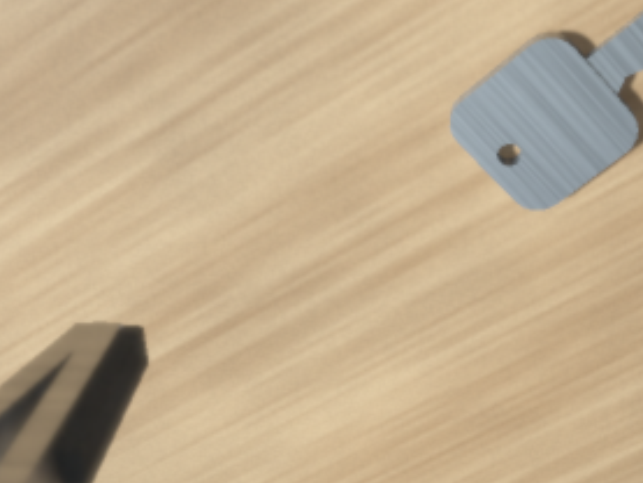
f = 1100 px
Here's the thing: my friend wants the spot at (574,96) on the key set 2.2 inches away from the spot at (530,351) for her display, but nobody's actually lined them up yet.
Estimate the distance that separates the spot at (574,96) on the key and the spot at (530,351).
2.1 inches
